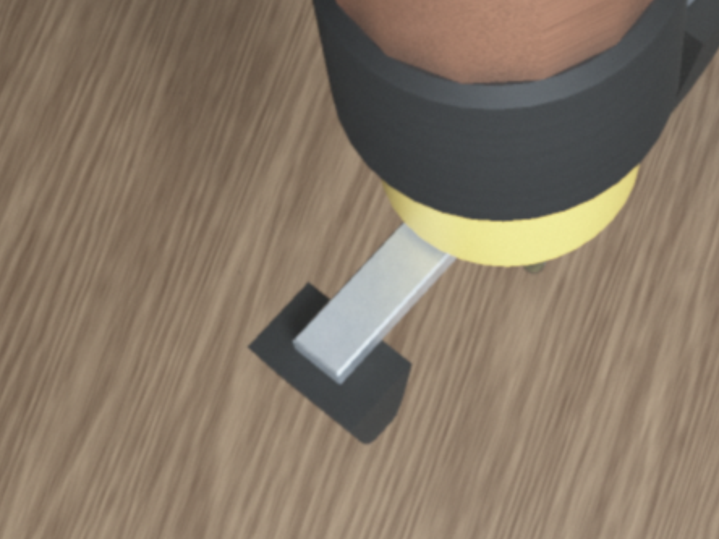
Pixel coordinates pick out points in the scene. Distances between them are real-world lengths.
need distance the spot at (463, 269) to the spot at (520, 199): about 267 millimeters
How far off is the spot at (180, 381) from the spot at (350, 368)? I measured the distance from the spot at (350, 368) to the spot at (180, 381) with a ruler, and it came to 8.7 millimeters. 8.7 millimeters can't be right. It looks like about 224 millimeters.
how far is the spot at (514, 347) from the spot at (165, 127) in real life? about 132 millimeters
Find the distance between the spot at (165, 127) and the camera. about 694 millimeters
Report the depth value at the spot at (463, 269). about 681 millimeters
